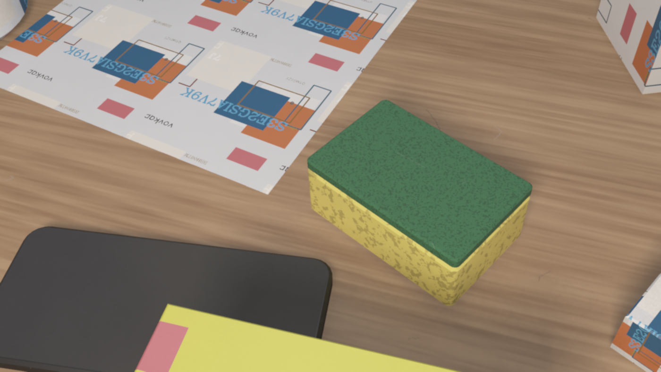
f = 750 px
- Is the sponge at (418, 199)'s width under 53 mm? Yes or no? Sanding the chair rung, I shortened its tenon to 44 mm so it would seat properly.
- no
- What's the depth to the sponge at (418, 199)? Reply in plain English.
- The z-distance from the camera to the sponge at (418, 199) is 325 mm.
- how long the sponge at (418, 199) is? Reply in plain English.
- The overall length of the sponge at (418, 199) works out to 93 mm.
